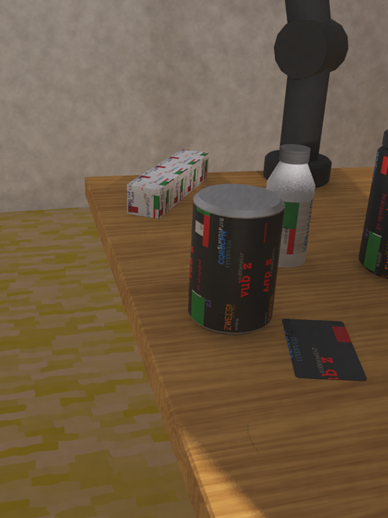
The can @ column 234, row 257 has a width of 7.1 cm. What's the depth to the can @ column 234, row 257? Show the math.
Actual span = 7.1 cm (from the question)
Opposite edges: (190, 256), (277, 262)
Span in pixels = sqrt((277 - 190)^2 + (262 - 256)^2) = 87 px
Focal length ≈ 590 px
Depth = focal length * actual span / span in pixels = 590 * 7.1 / 87 = 48.1 cm
